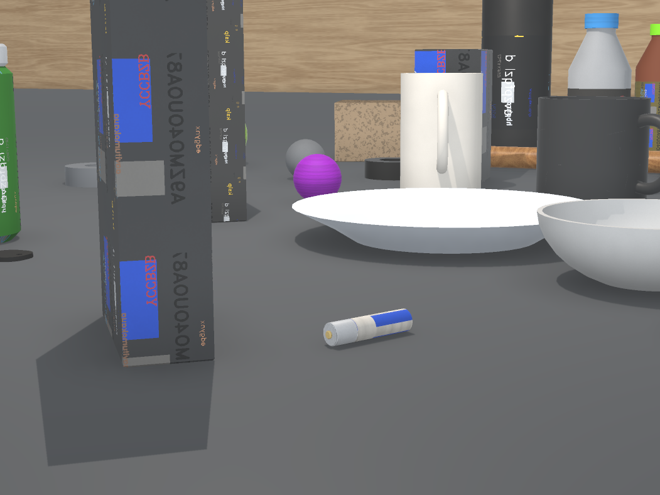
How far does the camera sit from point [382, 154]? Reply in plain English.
Close to 1362 mm.
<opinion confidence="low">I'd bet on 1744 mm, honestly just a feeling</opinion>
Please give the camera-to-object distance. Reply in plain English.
1362 mm.
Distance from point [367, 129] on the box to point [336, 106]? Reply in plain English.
My estimate is 47 mm.
